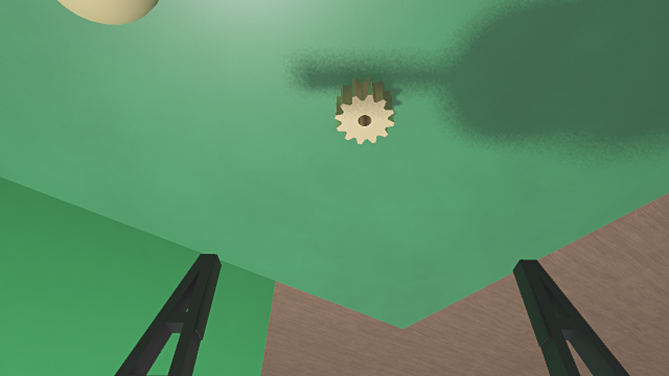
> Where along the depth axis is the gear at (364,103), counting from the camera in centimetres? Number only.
17.2
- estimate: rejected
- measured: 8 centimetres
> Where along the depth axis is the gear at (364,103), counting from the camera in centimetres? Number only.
8
